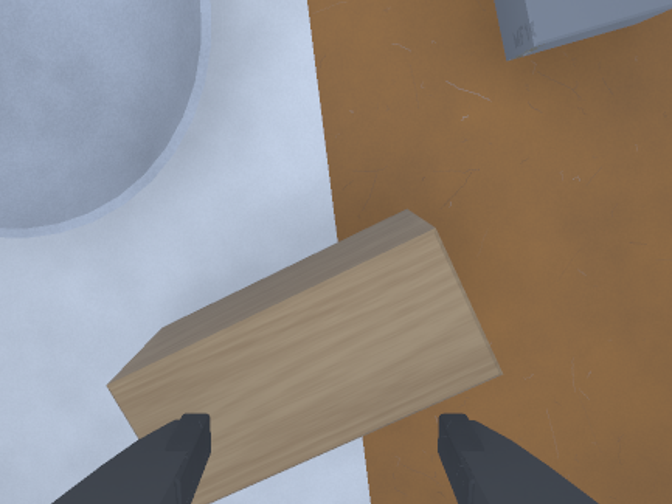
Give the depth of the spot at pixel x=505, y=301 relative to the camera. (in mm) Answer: Roughly 188 mm
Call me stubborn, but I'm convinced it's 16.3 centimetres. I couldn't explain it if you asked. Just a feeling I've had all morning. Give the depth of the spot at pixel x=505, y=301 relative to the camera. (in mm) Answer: Roughly 188 mm
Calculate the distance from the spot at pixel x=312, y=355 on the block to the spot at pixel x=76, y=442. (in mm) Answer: Roughly 122 mm
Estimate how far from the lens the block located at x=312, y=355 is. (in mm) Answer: Roughly 136 mm
